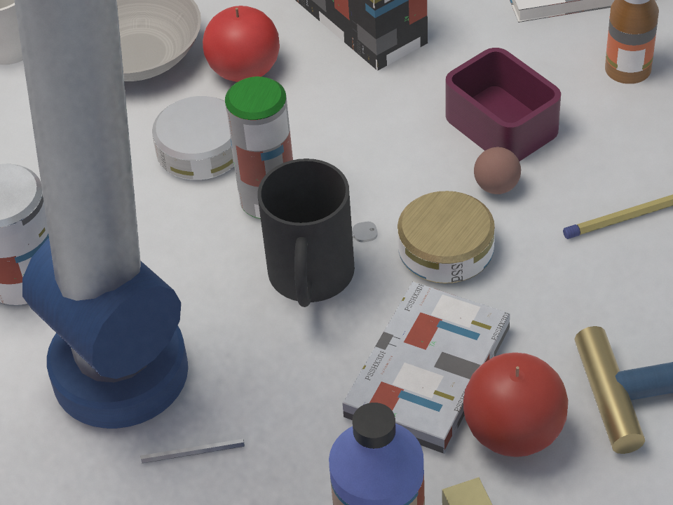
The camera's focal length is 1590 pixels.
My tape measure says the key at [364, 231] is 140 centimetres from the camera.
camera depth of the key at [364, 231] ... 140 centimetres
